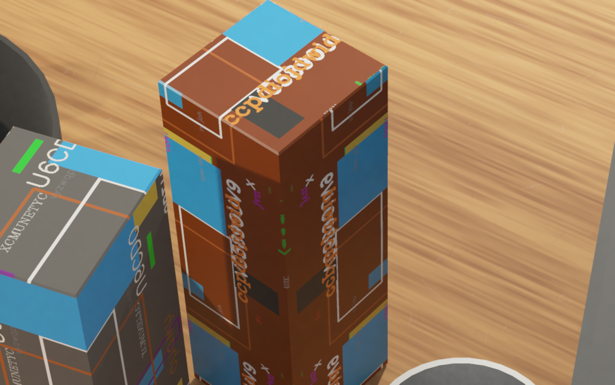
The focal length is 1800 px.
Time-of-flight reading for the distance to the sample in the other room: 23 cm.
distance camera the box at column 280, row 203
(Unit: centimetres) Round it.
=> 73
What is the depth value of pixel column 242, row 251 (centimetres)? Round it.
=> 78
